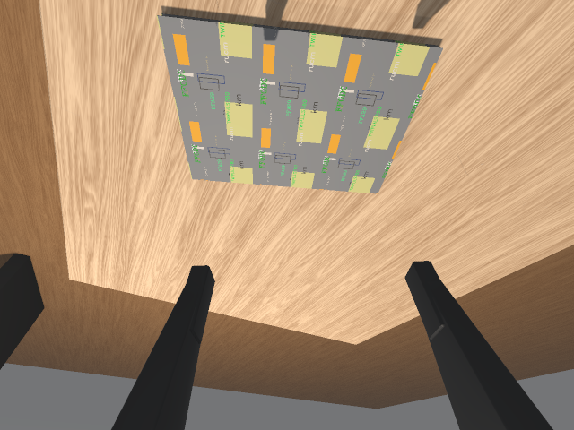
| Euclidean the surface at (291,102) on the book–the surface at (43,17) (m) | 0.192 |
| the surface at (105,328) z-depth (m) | 2.235 |
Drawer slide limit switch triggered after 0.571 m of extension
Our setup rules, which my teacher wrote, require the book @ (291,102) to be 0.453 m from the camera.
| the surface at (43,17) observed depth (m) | 0.186 |
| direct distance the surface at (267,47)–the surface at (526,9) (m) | 0.186 |
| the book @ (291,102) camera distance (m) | 0.218 |
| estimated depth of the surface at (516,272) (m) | 1.551 |
